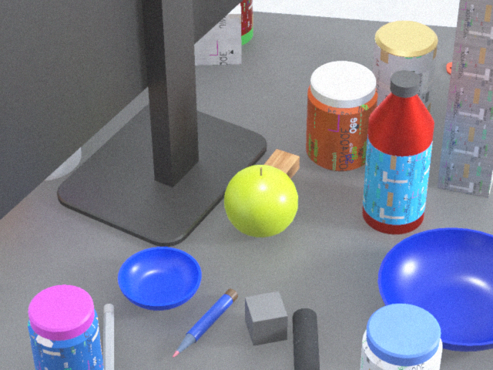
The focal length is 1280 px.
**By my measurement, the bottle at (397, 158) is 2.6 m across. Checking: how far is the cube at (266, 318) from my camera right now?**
around 49.8 in

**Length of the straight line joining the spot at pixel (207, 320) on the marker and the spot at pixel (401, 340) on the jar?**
around 9.4 in

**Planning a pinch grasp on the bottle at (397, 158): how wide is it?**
I think there's been a mix-up: it looks like 2.6 in, not 2.6 m.

